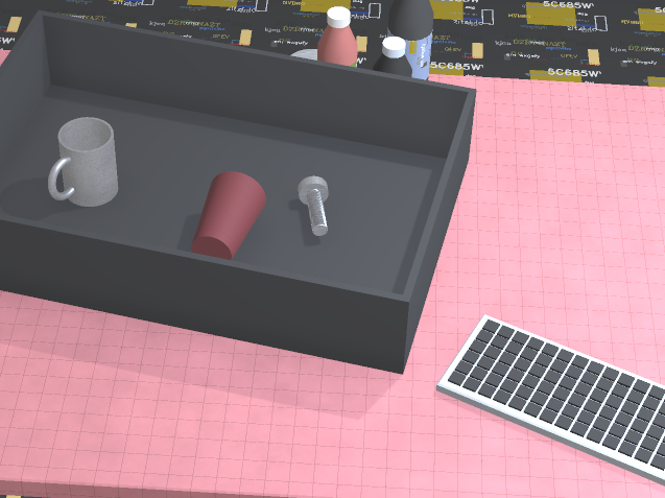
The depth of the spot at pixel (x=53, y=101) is 2.2 metres.
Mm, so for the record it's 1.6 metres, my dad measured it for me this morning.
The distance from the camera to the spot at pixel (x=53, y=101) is 1.6 metres.
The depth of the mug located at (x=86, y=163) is 1.45 metres.
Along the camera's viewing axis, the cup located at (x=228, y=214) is 1.42 metres out.
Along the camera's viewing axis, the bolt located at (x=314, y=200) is 1.47 metres out.
